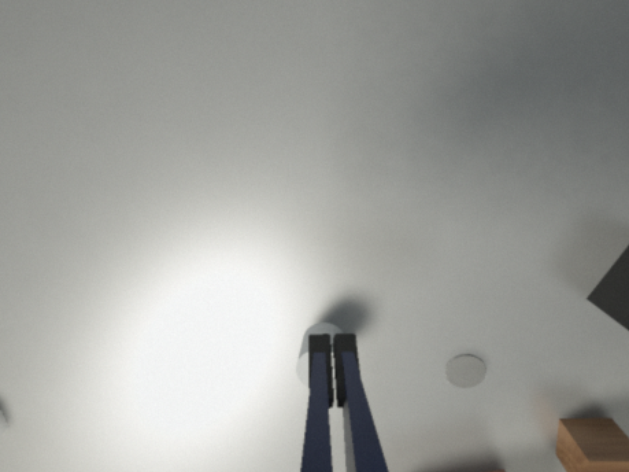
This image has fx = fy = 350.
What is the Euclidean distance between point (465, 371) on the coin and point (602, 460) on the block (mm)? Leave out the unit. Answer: 79
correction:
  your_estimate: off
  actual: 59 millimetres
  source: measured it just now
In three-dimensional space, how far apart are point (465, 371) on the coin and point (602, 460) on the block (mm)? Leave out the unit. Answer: 59
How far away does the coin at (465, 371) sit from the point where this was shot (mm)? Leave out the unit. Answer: 158
